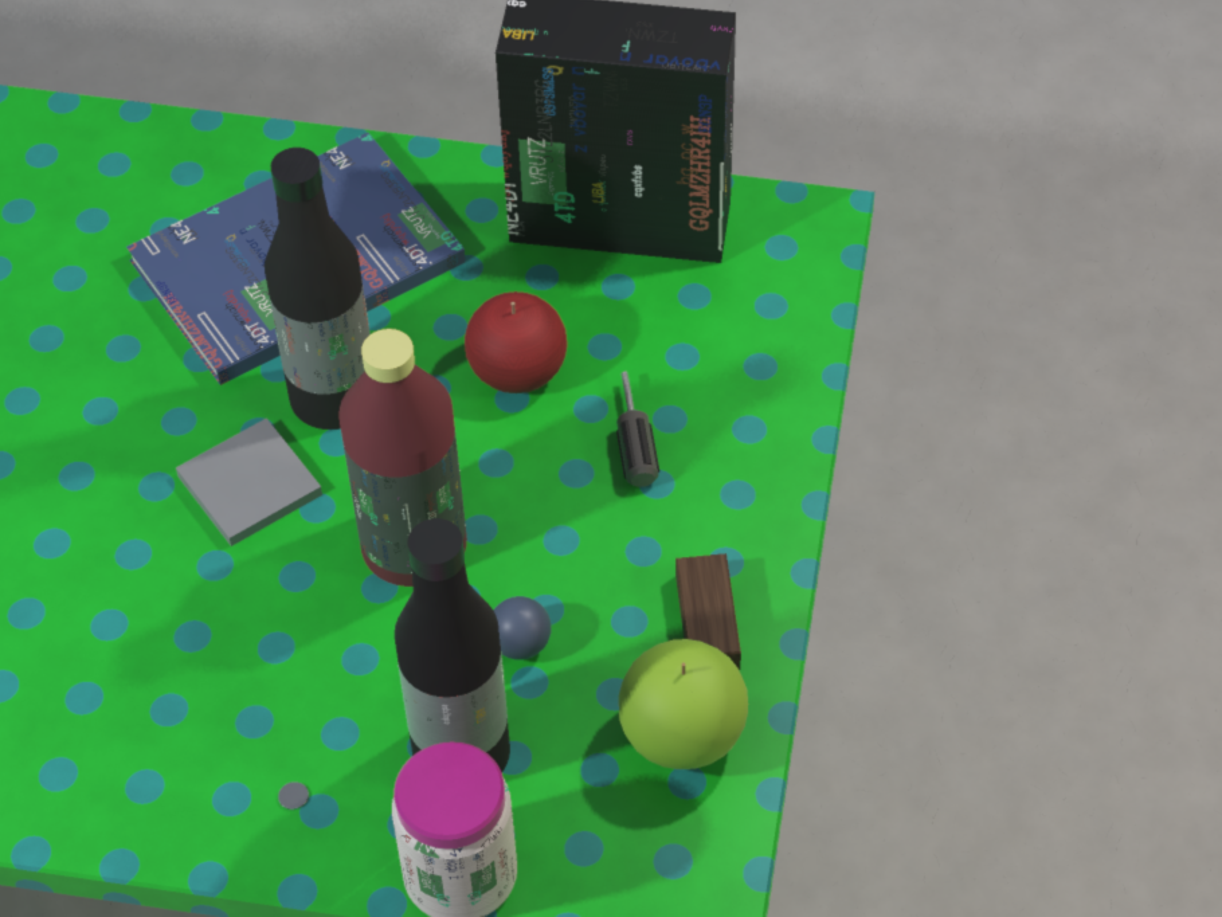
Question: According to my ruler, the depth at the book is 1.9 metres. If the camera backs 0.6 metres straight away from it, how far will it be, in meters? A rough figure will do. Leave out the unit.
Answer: 2.5

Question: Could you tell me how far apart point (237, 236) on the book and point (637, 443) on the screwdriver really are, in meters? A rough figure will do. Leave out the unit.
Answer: 0.3

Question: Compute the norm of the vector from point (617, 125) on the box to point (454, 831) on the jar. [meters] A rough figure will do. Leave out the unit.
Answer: 0.5

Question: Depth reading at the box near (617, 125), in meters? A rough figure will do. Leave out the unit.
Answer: 1.8

